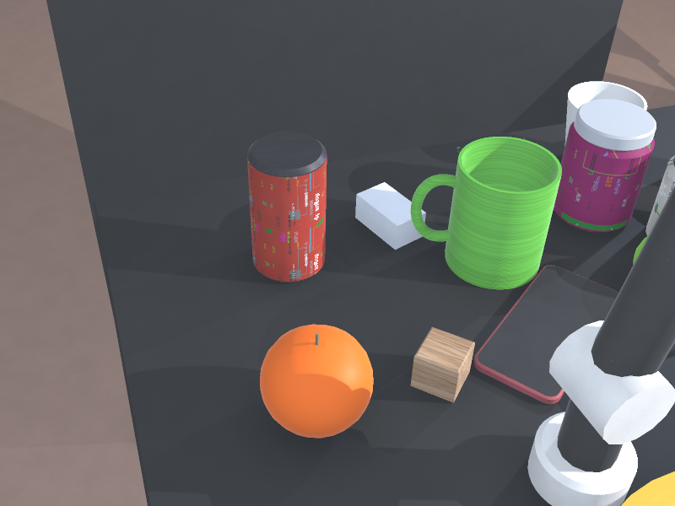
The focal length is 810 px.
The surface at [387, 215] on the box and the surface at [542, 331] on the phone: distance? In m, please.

approximately 0.178 meters

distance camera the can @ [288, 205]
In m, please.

approximately 0.669 meters

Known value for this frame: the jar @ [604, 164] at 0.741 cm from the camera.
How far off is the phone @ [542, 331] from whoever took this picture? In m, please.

approximately 0.679 meters

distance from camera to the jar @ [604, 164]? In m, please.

0.741 cm can't be right. It looks like about 0.741 meters.

